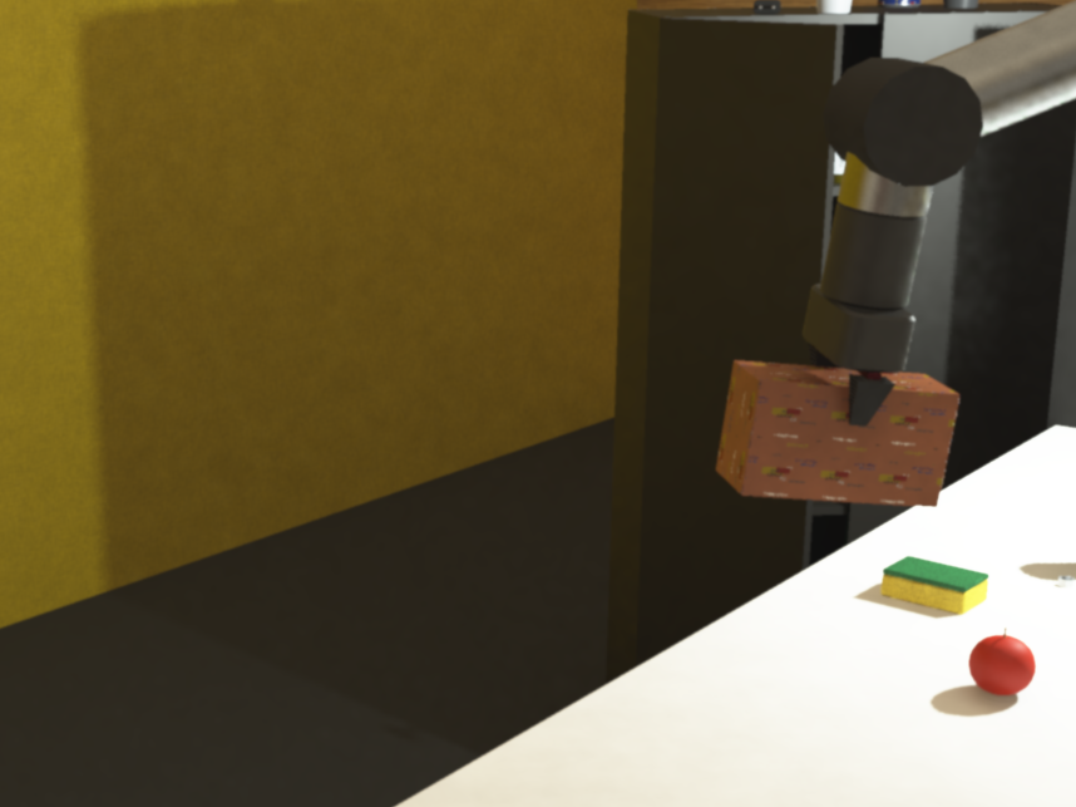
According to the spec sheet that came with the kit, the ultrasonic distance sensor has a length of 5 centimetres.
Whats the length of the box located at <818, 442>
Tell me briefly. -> close to 18 centimetres
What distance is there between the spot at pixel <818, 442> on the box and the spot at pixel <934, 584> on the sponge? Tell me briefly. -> Just about 52 centimetres.
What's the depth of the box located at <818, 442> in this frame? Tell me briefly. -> I'd say 153 centimetres.
